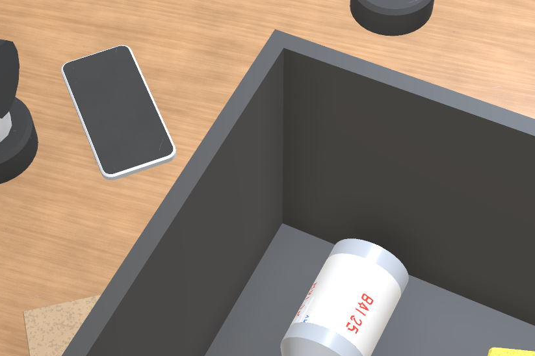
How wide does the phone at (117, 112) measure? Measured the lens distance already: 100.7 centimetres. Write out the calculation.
Depth = 100.7 cm (your figure)
Edges: (83, 126), (153, 98)
Apparent size = √((153 − 83)² + (126 − 98)²) = 75 px
Focal length ≈ 1110 px
Physical size = depth × apparent size / focal length = 100.7 × 75 / 1110 = 6.8 cm
